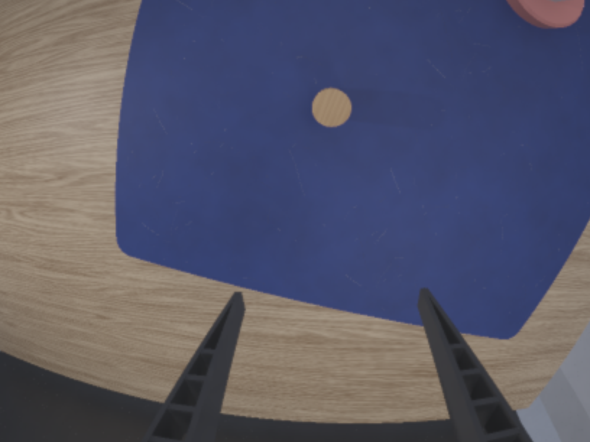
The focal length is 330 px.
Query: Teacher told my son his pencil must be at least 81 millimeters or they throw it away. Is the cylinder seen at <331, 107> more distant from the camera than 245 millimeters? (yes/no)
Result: no
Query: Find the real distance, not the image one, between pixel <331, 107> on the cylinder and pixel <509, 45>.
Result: ~177 millimeters
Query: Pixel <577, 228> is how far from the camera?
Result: ~274 millimeters
